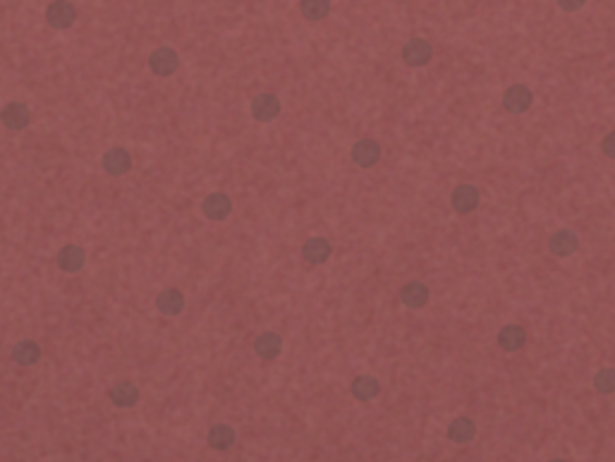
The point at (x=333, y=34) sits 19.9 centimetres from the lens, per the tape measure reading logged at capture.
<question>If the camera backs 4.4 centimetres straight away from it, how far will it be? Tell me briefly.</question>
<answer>Going by the figure you gave, it's 24.3 centimetres.</answer>
